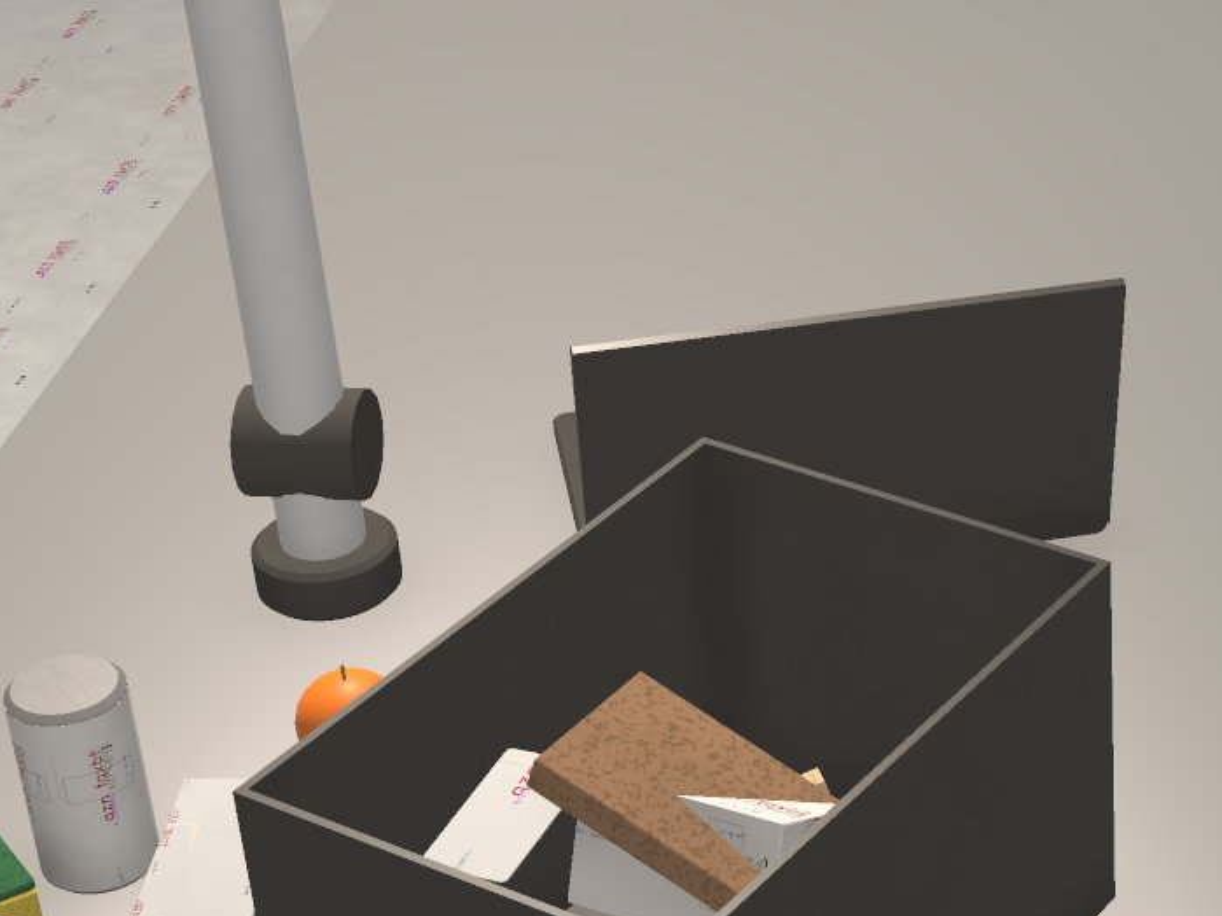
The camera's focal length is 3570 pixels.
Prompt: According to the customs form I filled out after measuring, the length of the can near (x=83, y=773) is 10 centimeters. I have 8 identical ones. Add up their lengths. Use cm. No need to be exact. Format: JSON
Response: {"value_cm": 80}

